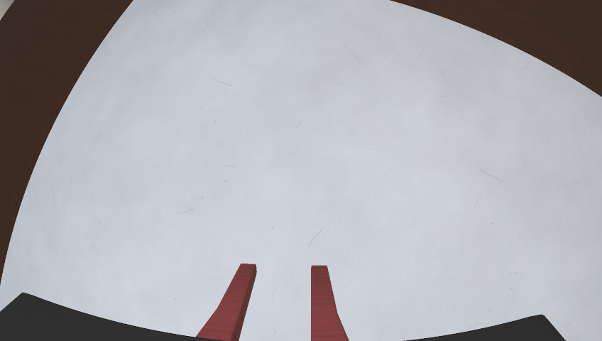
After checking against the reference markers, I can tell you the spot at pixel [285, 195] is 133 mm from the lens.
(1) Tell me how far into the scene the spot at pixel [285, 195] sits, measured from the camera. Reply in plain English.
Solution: The depth of the spot at pixel [285, 195] is 133 mm.
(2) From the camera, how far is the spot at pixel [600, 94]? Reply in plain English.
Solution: The distance between the lens and the spot at pixel [600, 94] is 824 mm.
